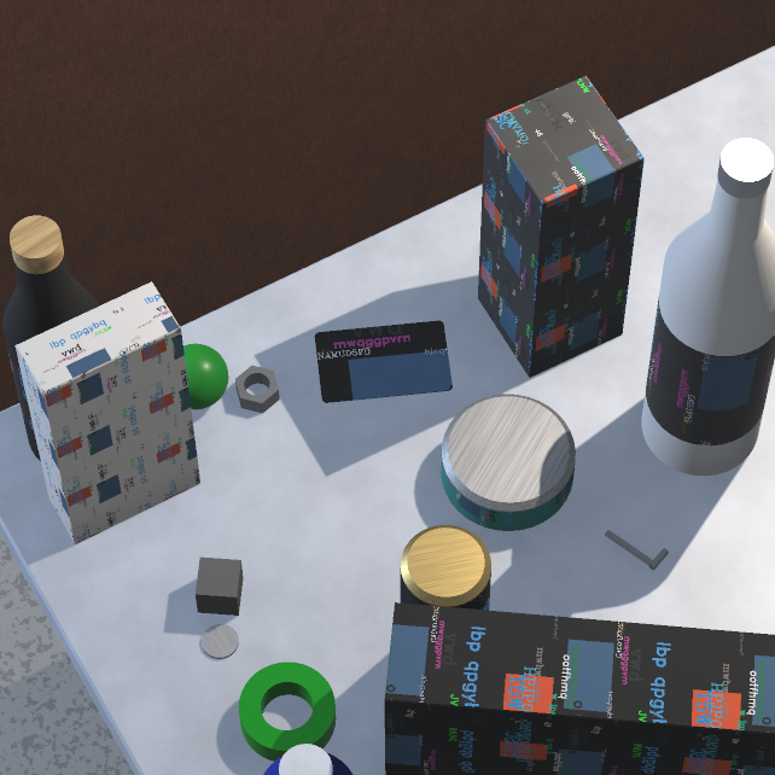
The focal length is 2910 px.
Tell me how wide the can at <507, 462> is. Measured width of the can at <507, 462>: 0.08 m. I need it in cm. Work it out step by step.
True size = 8.0 cm (from the question)
There's nothing to calculate: the width is 8.0 cm.
